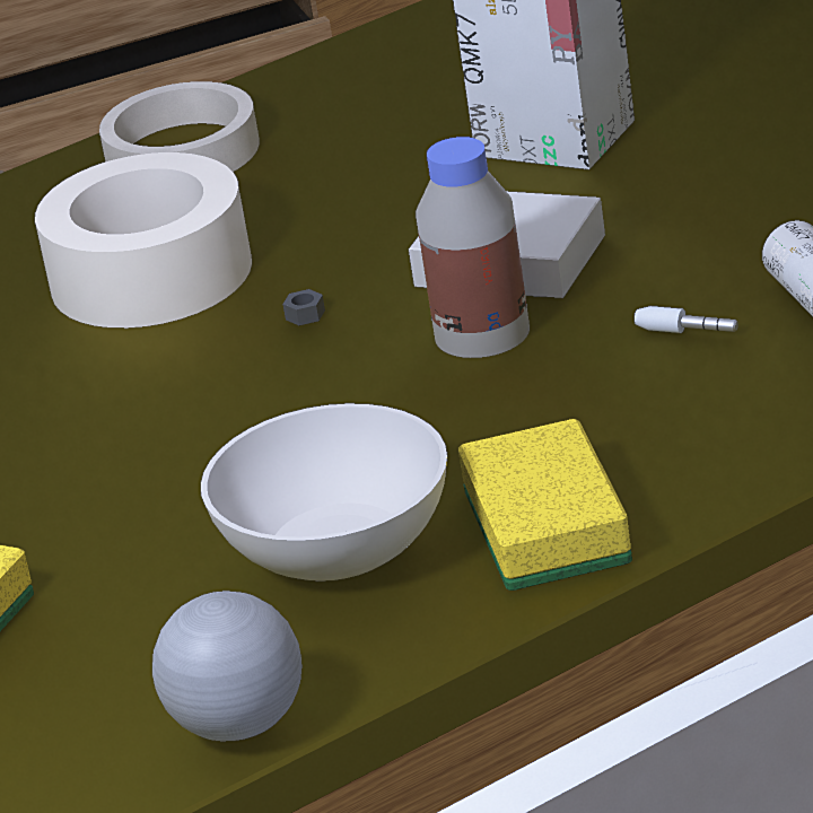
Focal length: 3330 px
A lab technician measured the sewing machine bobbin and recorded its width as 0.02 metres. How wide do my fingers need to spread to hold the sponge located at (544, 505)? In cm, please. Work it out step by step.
Depth ~ 157.9 cm
Endpoints: (477, 519), (612, 488)
Span in pixels = sqrt((612 - 477)**2 + (519 - 488)**2) = 139 px
True span = depth * span in pixels / focal length = 157.9 * 139 / 3330 = 6.6 cm
